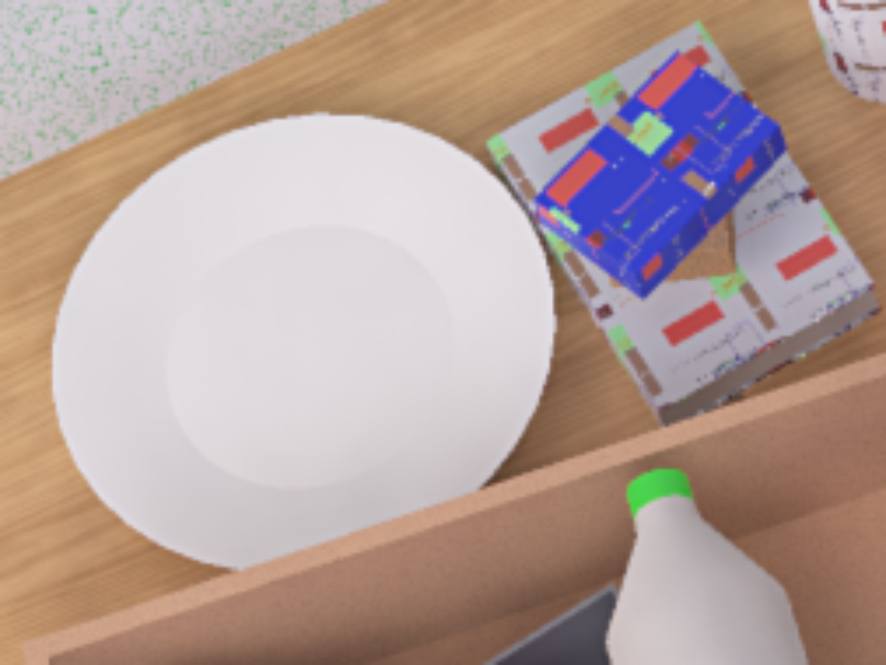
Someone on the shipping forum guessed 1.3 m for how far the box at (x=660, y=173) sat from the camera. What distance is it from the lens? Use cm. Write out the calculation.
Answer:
Real size ≈ 7.6 cm
Opposite edges: (606, 123), (712, 224)
Size in pixels = sqrt((712 - 606)^2 + (224 - 123)^2) = 146 px
Focal length ≈ 6190 px
Distance from the camera = focal length * real size / size in pixels = 6190 * 7.6 / 146 = 322.2 cm
